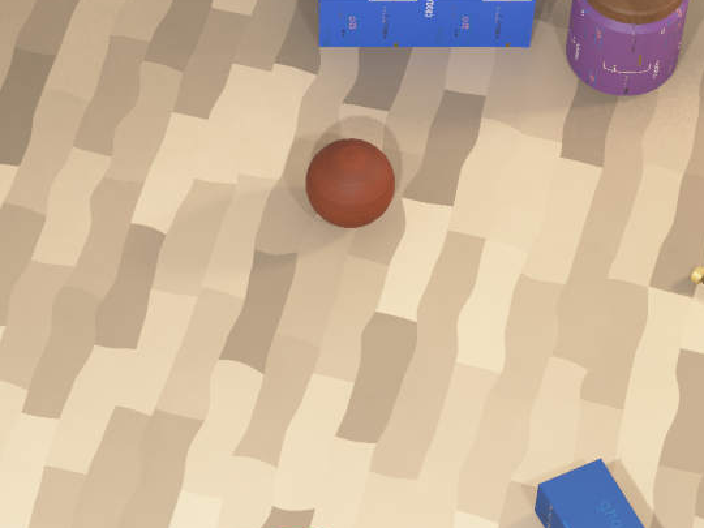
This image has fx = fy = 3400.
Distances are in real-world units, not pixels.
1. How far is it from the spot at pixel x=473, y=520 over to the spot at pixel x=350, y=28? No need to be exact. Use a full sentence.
Measured in 3D, the distance from the spot at pixel x=473, y=520 to the spot at pixel x=350, y=28 is 0.4 m.
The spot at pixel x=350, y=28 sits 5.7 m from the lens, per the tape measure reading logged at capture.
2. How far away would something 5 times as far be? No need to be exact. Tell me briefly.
That would be 28.5 m.
